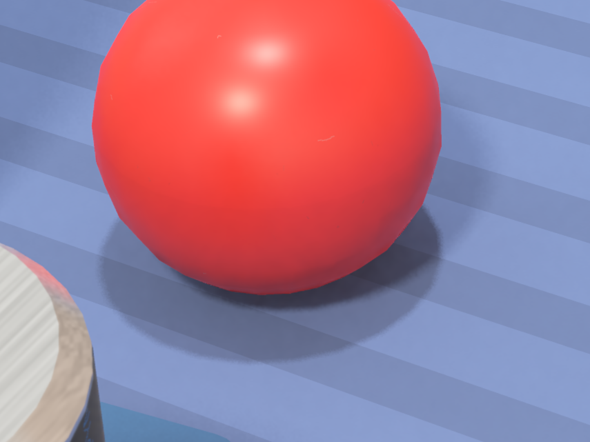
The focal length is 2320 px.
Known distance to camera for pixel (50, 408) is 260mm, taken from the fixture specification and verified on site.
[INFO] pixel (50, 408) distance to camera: 260mm.
